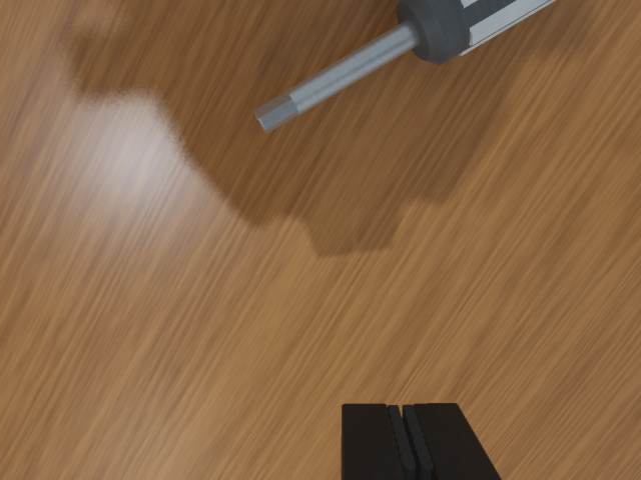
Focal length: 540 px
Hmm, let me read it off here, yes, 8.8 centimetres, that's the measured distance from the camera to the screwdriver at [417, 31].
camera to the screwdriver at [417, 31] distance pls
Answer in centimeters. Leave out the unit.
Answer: 8.8
